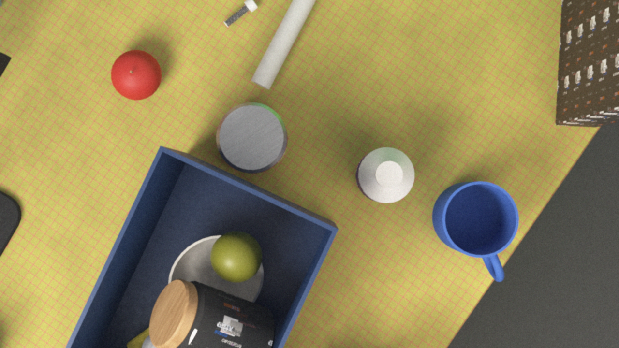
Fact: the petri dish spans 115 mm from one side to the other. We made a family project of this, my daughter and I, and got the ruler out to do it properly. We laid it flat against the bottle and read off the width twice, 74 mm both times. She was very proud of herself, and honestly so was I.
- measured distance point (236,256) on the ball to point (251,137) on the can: 183 mm
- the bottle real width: 74 mm
